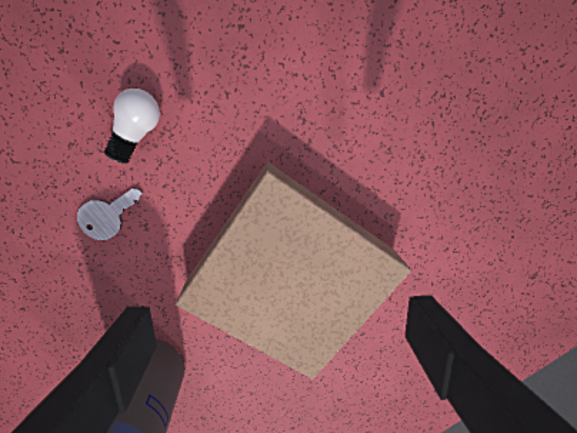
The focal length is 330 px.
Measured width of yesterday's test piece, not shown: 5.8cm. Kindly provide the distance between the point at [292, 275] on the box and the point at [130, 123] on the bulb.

Around 11.9cm

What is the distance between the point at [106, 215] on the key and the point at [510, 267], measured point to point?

Around 27.2cm

